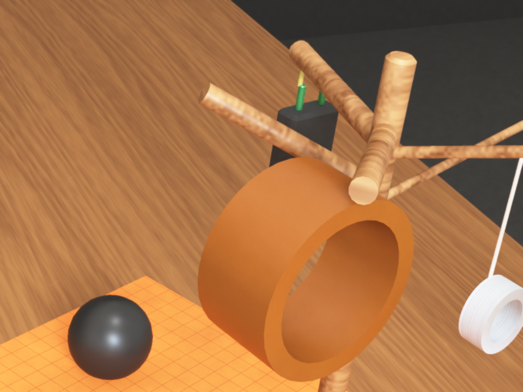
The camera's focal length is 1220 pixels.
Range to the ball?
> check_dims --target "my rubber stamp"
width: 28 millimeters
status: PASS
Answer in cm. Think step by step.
True size ~ 5.6 cm
Opposite edges: (67, 337), (152, 337)
Size in the image = 152 - 67 = 85 px
Depth = focal length * true size / size in the image = 1220 * 5.6 / 85 = 80.4 cm
